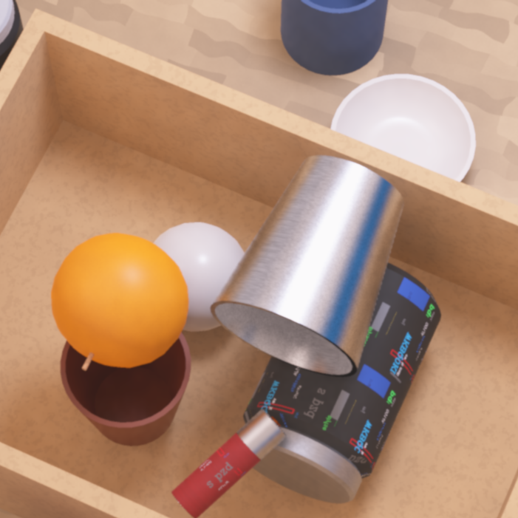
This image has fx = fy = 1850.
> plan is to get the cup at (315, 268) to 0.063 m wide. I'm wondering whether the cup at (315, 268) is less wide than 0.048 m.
No
